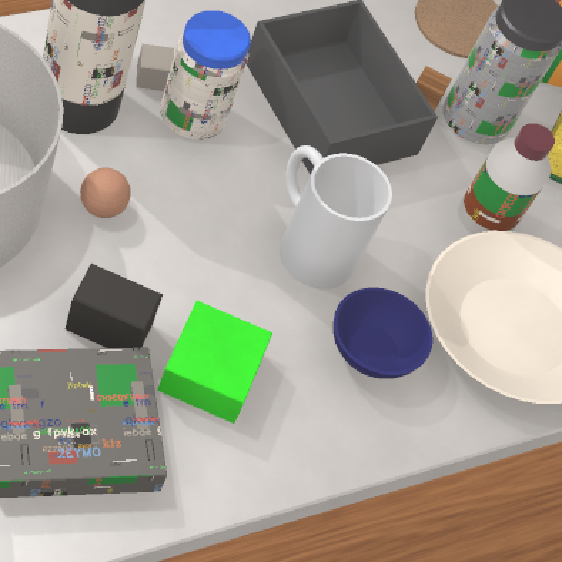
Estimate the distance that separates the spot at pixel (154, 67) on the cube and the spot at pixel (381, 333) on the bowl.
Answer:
Approximately 12.4 inches
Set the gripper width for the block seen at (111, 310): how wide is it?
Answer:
Approximately 2.5 inches
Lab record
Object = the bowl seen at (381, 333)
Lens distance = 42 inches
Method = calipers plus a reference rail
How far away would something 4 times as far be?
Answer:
168 inches
